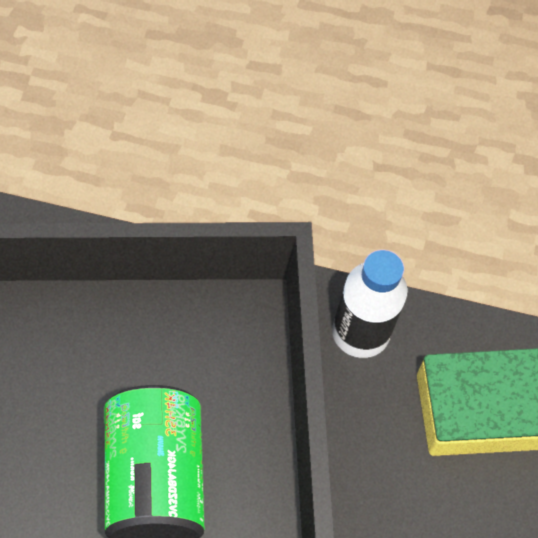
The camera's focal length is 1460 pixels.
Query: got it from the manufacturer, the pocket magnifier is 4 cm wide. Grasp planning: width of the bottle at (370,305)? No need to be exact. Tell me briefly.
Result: In reality, the bottle at (370,305) is 5 cm wide.
